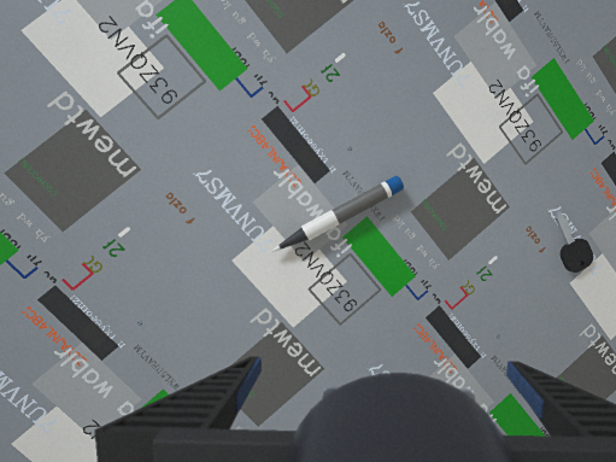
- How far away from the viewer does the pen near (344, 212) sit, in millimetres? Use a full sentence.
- The depth of the pen near (344, 212) is 232 mm.
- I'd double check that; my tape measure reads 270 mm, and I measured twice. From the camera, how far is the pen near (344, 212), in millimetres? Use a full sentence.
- The range from the camera to the pen near (344, 212) is 270 mm.
